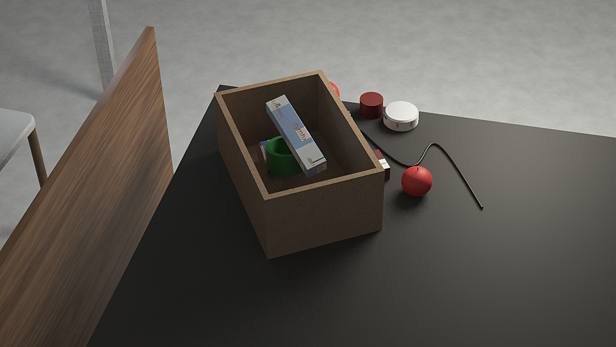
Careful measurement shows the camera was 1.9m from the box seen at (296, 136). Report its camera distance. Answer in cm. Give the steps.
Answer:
Depth: about 190.0 cm, as given
So the depth is 190.0 cm.
